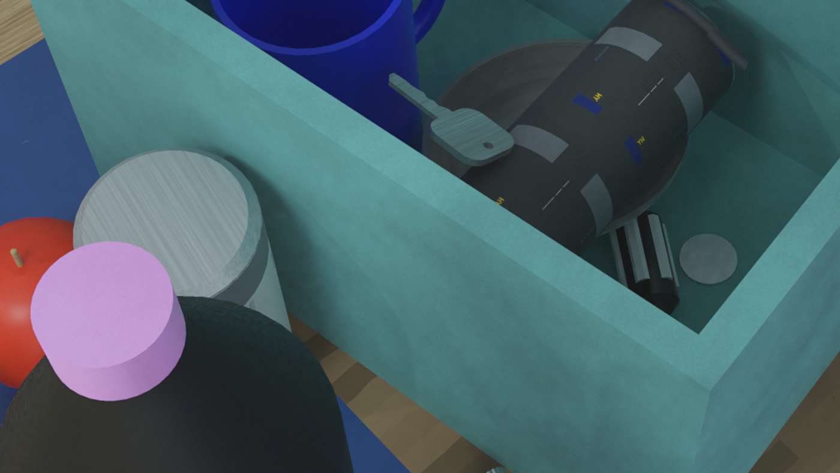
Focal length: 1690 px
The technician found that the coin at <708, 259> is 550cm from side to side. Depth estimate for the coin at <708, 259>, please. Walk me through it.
550cm can't be right, so I'll go by the picture.
Physical span ≈ 2.4 cm
Edges: (678, 259), (737, 259)
Apparent span = 737 − 678 = 59 px
Distance from the camera = focal length × physical span ÷ apparent span = 1690 × 2.4 ÷ 59 = 68.7 cm
